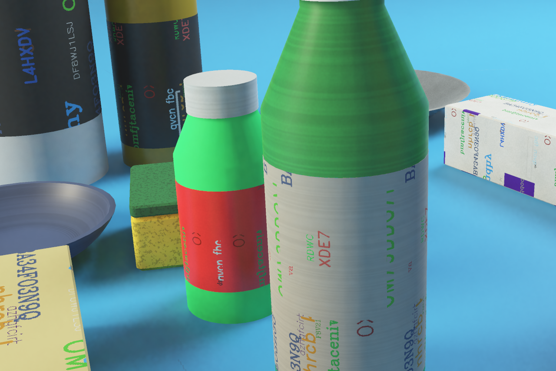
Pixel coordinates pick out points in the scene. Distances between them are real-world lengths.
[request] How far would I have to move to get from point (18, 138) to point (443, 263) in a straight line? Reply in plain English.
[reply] It comes to 10.4 inches.
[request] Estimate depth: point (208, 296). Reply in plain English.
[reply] 13.9 inches.
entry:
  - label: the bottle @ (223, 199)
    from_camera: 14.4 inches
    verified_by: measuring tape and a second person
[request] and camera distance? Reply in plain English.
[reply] I'll go with the given 14.4 inches.
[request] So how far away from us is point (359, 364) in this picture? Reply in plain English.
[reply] That's 11.5 inches.
